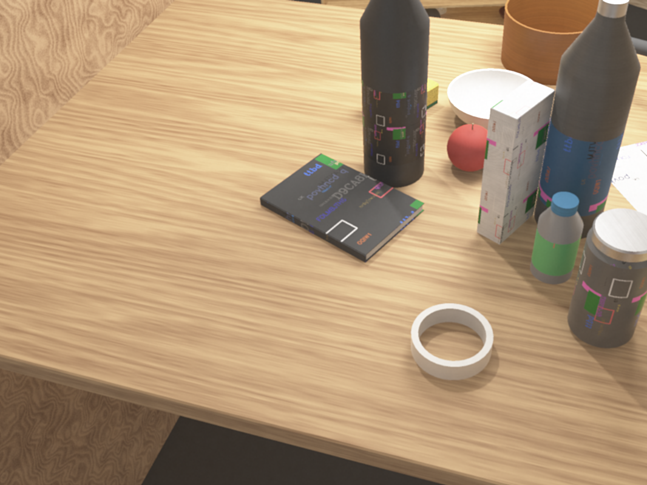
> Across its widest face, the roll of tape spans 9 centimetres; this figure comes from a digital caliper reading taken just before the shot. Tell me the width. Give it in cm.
9 centimetres
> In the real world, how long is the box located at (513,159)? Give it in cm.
20.8 centimetres
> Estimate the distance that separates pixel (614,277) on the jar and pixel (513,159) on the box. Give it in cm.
19.6 centimetres
